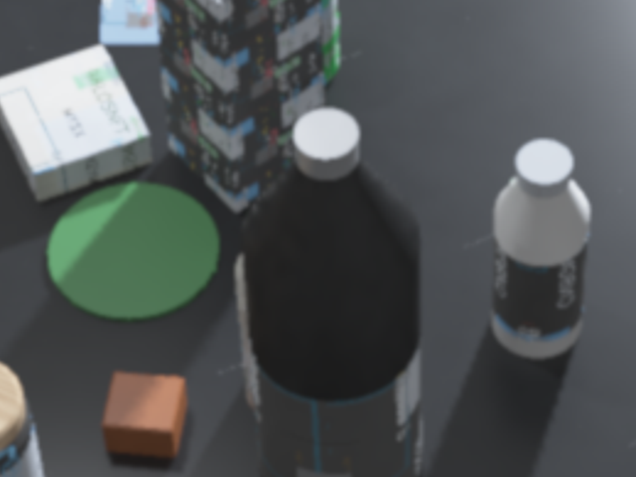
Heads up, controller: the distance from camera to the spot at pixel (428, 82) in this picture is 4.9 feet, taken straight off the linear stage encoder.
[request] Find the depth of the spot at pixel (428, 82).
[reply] 4.9 feet
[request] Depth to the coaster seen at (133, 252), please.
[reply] Roughly 4.7 feet
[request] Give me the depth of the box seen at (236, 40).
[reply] Roughly 4.4 feet
